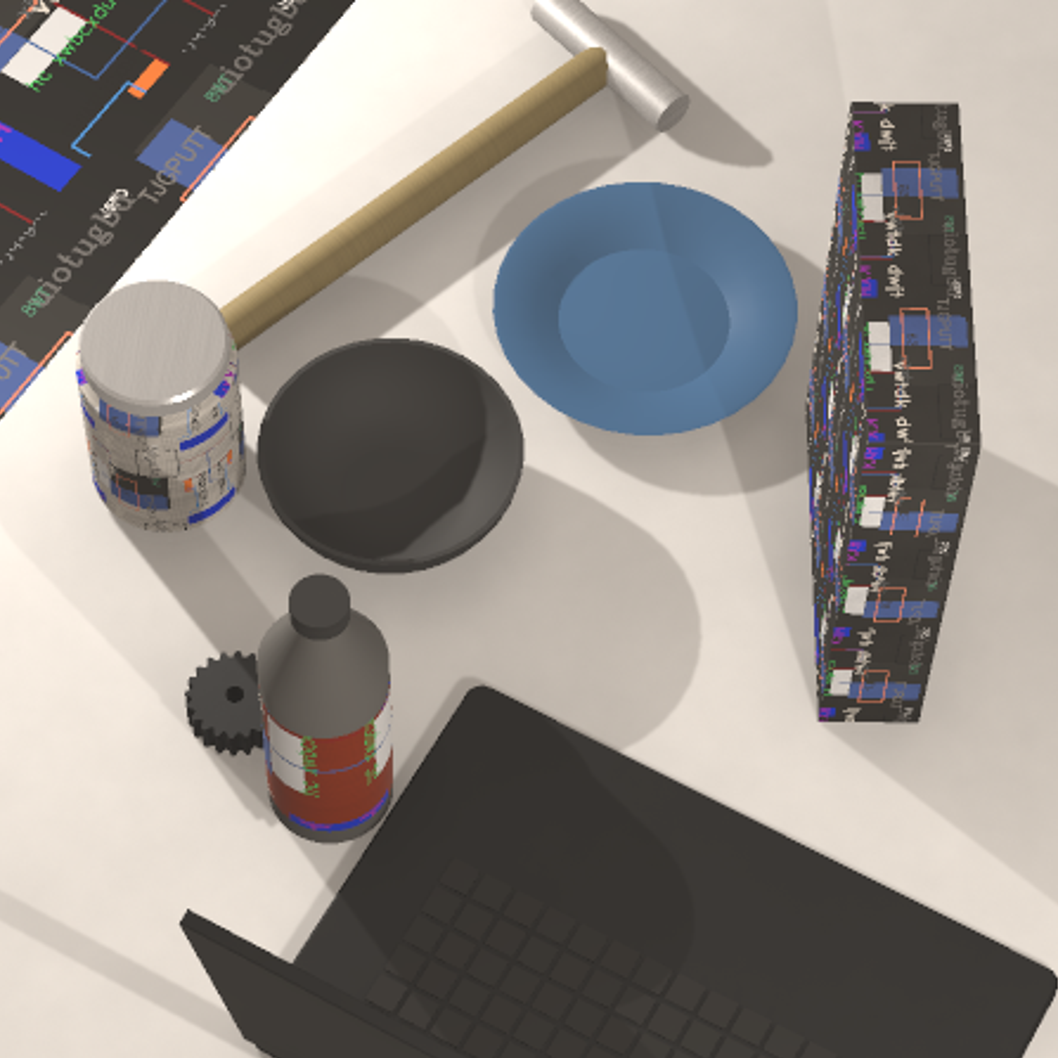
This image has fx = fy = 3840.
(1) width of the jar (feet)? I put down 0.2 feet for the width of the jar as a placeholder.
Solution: 0.3
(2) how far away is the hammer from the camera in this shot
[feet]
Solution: 7.3
